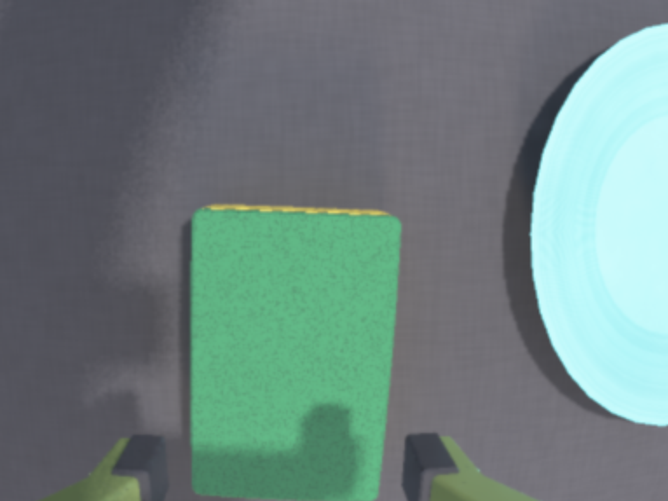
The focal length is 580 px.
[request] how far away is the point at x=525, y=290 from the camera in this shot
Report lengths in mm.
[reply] 246 millimeters
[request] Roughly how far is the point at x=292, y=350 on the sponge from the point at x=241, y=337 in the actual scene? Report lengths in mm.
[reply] 19 millimeters
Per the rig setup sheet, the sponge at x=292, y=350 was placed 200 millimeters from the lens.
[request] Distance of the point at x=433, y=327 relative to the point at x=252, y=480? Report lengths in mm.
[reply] 96 millimeters
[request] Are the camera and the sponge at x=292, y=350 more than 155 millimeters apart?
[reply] yes
